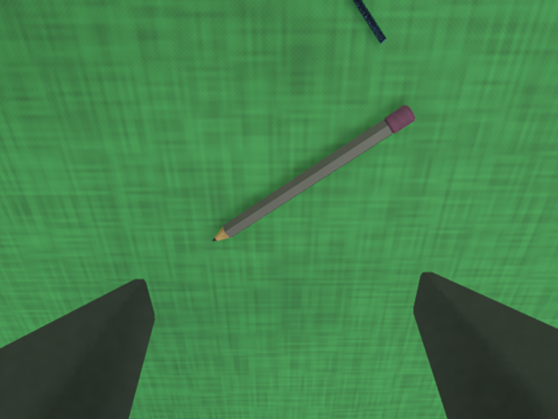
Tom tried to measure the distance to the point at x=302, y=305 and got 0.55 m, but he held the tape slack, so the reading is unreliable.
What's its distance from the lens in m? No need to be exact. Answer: 0.2 m
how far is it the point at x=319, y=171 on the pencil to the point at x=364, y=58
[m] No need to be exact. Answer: 0.05 m
